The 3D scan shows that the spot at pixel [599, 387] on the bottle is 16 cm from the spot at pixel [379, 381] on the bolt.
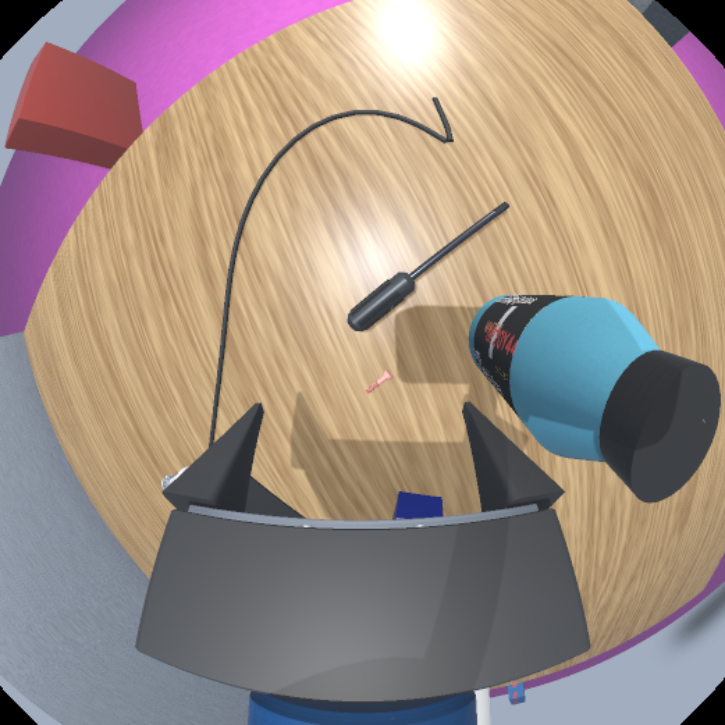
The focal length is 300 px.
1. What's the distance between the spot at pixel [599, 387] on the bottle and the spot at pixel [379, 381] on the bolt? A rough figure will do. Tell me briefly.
I get 16 cm.
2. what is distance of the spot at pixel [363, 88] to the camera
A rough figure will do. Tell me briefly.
The depth is 17 cm.
